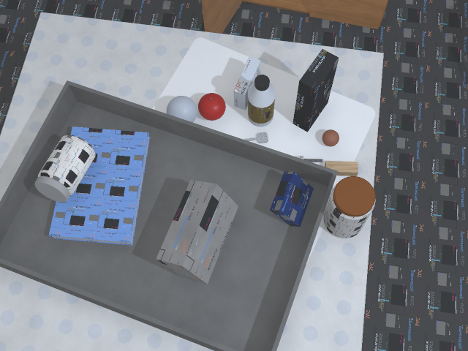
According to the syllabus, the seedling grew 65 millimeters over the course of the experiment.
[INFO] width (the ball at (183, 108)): 61 millimeters.
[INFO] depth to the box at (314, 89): 1170 millimeters.
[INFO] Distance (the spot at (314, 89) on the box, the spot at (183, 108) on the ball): 287 millimeters.
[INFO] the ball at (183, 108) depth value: 1290 millimeters.
